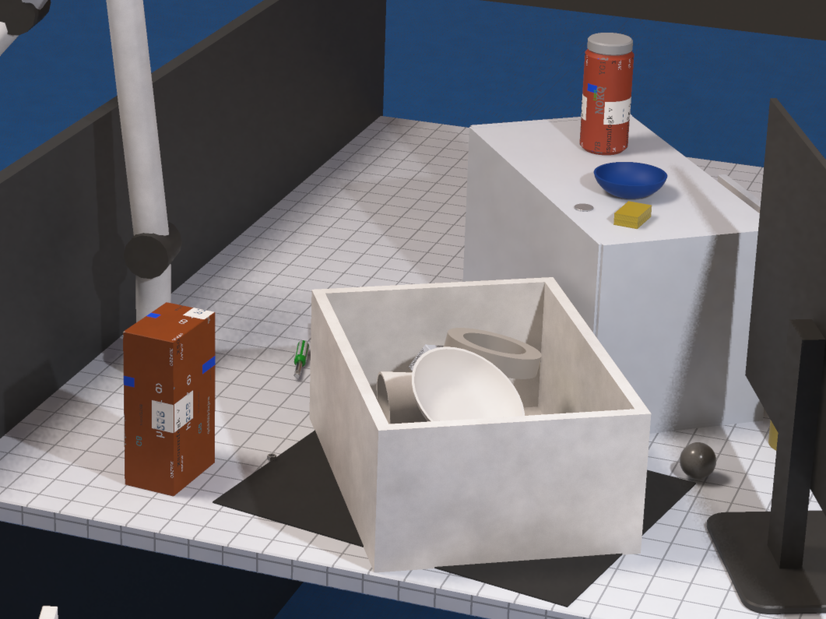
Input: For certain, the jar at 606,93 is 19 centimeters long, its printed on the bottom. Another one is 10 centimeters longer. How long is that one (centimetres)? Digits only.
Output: 29
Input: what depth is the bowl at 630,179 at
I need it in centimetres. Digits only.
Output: 377
